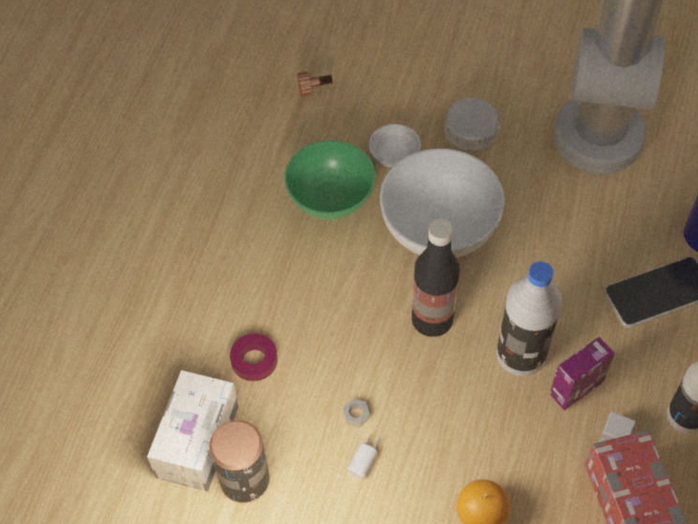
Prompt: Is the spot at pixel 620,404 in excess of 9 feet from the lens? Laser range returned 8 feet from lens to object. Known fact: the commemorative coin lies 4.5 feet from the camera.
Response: no

